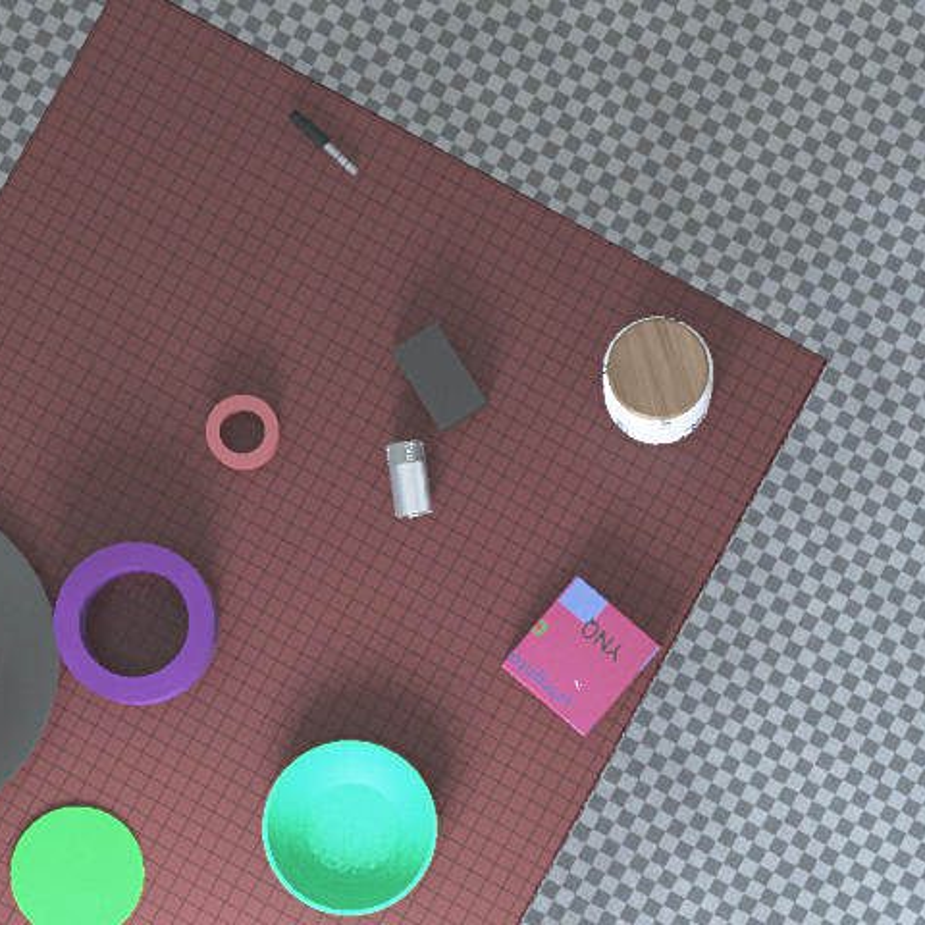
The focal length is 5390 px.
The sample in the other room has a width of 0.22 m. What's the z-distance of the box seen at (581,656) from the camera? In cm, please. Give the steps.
True size ≈ 7.4 cm
Edges: (540, 621), (622, 691)
Size in pixels = sqrt((622 - 540)^2 + (691 - 621)^2) = 108 px
Distance from the camera = focal length * true size / size in pixels = 5390 * 7.4 / 108 = 369.3 cm
